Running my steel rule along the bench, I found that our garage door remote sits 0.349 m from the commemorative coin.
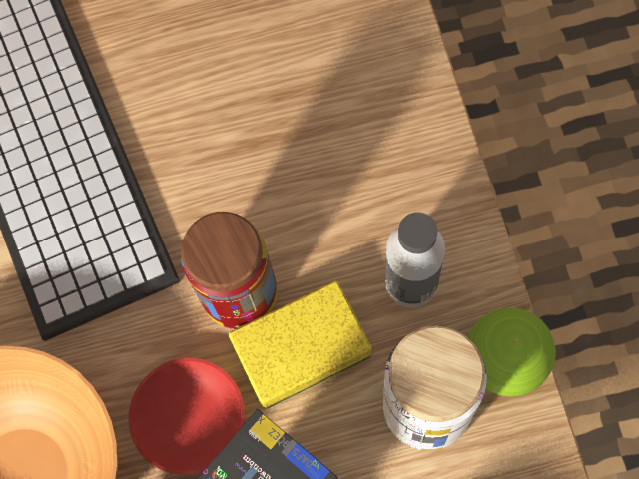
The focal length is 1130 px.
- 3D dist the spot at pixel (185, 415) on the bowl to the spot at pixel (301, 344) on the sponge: 0.118 m.
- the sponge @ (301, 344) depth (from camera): 0.958 m.
